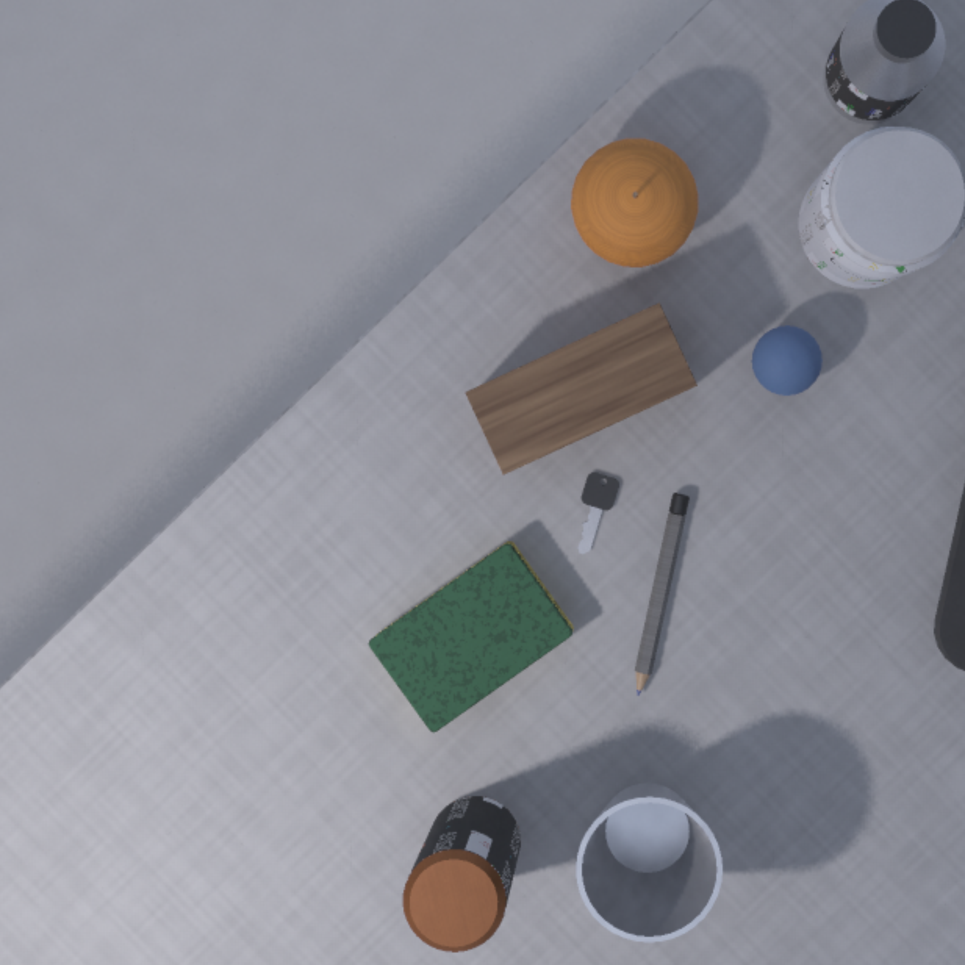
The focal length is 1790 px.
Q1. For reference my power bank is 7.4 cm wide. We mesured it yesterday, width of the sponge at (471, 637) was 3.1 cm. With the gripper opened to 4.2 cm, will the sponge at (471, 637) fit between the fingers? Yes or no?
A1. Yes

